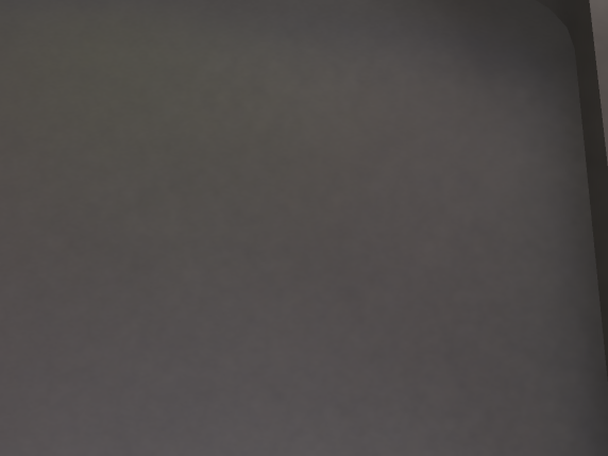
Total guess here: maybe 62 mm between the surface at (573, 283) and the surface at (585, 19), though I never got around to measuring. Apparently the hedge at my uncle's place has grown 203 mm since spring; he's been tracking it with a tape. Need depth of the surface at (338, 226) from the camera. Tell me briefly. Around 287 mm.
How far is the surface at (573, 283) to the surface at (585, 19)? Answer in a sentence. The distance is about 47 mm.
